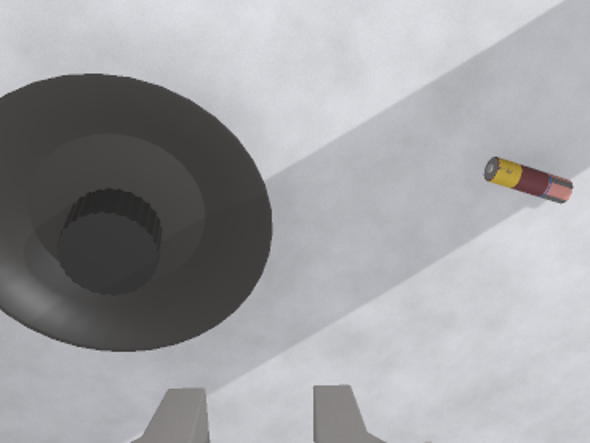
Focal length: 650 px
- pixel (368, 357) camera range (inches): 17.2
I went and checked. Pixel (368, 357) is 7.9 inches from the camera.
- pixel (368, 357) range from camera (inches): 7.9
